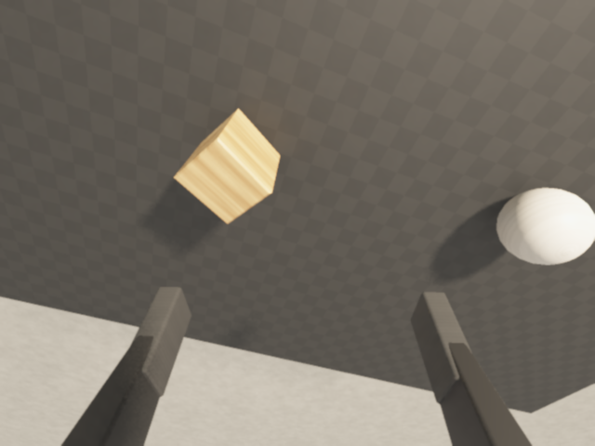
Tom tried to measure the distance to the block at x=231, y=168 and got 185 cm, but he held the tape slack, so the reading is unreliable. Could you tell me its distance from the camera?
12 cm.
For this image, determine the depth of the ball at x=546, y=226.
13.8 cm.
